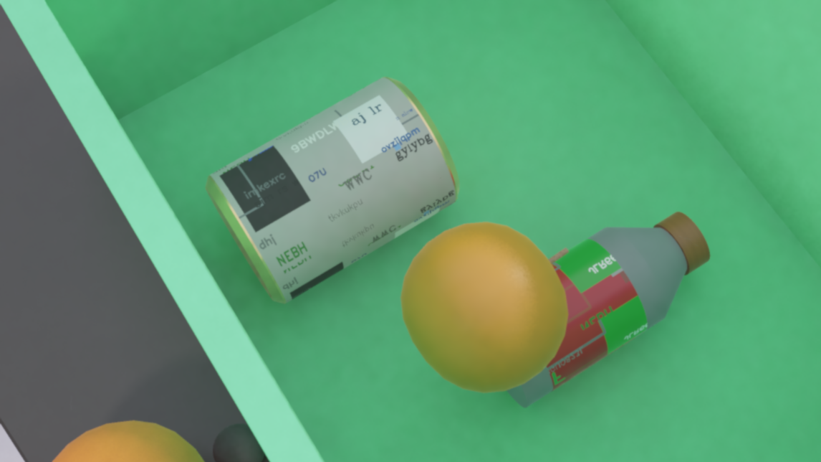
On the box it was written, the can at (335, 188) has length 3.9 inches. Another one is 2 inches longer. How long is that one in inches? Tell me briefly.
That comes to 5.9 inches.

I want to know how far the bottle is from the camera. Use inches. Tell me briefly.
19.3 inches.

